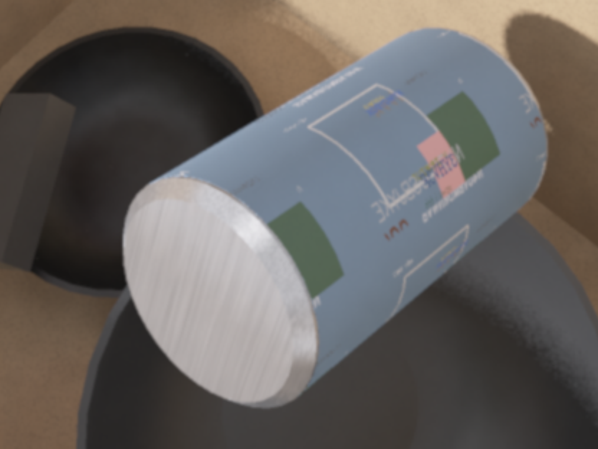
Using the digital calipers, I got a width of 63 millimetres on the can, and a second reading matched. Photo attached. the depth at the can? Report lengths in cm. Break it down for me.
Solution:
Real size ≈ 6.3 cm (given)
Edge pixels: (262, 118), (413, 297)
Apparent size = √((413 - 262)² + (297 - 118)²) = 234 px
Focal length ≈ 1230 px
Distance from the camera = focal length · real size / apparent size = 1230 · 6.3 / 234 = 33.1 cm
